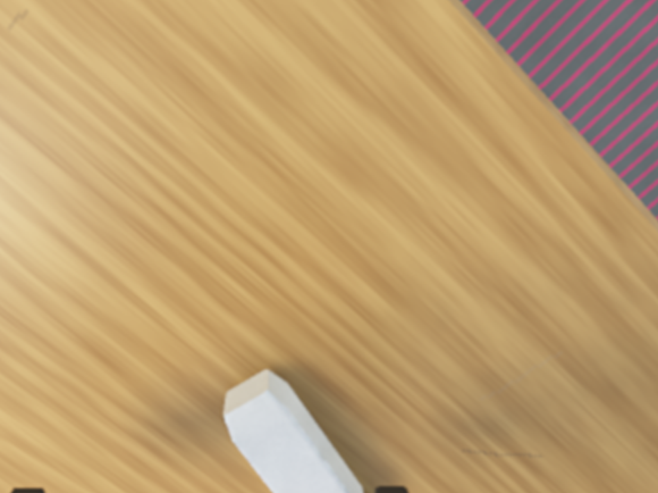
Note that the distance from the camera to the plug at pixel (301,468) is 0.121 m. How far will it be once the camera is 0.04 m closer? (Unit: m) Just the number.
0.081

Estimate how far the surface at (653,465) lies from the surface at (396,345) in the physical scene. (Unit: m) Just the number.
0.072

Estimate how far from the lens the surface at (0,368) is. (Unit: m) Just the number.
0.122

